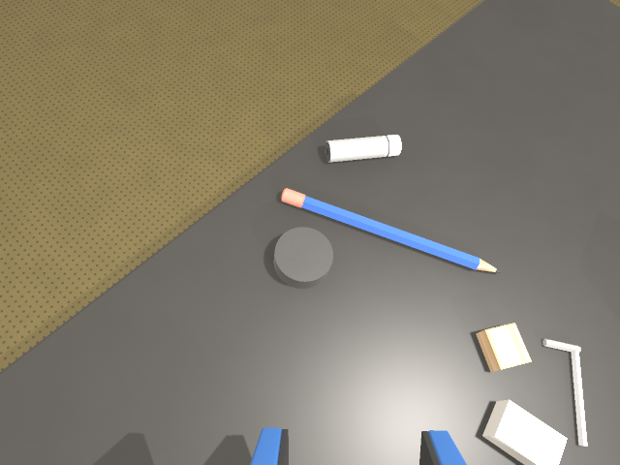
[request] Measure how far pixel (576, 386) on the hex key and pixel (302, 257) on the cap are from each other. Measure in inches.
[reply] Roughly 6.7 in.
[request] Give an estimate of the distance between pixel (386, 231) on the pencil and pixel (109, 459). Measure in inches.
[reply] Roughly 7.4 in.
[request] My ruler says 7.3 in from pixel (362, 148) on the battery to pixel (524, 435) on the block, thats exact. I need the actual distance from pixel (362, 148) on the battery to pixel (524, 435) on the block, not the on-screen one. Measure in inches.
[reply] 7.3 in.
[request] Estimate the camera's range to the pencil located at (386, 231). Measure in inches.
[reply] Roughly 10.3 in.
